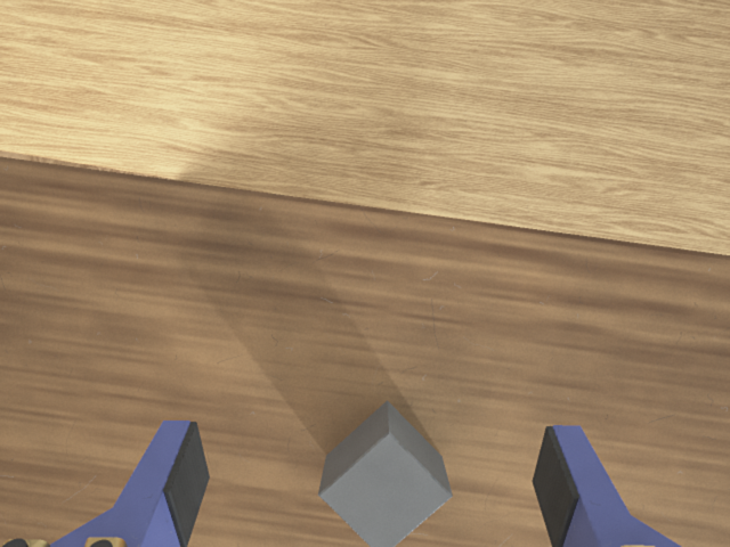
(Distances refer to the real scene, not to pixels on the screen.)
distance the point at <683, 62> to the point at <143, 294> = 1.203 meters
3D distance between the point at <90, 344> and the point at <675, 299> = 0.256 meters
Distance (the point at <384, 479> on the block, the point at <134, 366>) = 0.121 meters
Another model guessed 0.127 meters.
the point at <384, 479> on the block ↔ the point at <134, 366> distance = 0.121 meters
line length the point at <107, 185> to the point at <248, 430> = 0.123 meters
